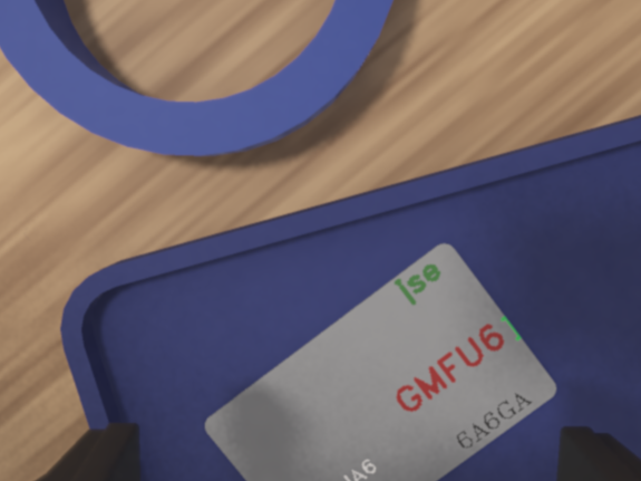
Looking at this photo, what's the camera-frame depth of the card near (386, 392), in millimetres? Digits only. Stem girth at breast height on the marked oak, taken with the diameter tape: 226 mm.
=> 189
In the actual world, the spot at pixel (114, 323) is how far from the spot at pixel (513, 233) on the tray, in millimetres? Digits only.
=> 113
